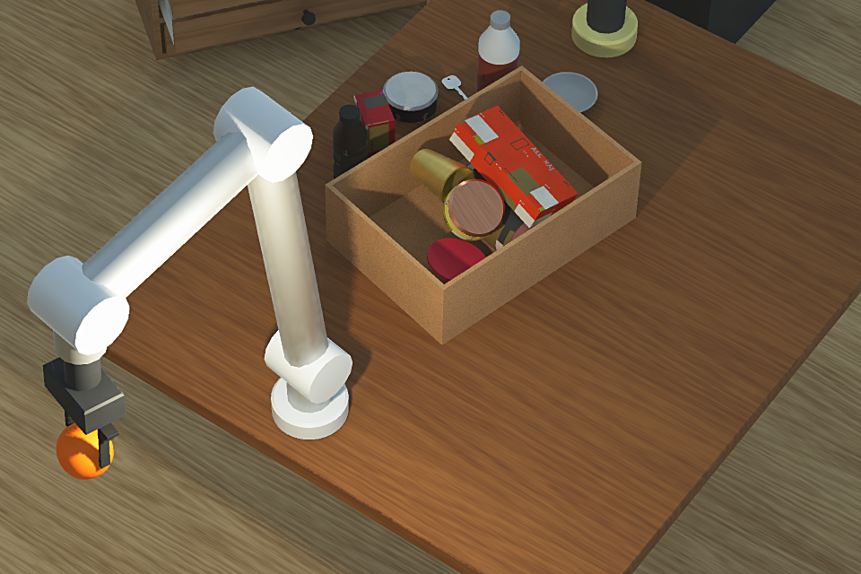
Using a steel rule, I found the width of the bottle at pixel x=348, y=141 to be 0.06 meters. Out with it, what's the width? 0.06 meters
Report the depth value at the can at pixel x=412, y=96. Approximately 4.8 meters
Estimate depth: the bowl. Approximately 4.87 meters
